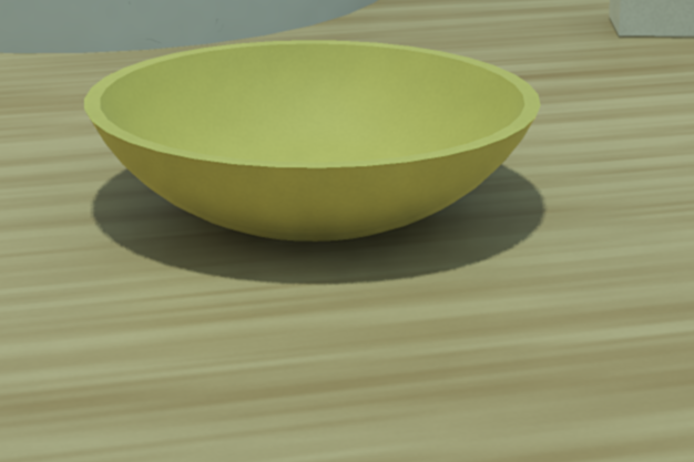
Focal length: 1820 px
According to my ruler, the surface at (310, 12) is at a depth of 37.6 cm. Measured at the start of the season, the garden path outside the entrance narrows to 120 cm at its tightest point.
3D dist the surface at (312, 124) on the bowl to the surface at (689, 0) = 10.9 cm
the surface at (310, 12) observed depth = 37.6 cm
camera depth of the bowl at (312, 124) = 29.1 cm
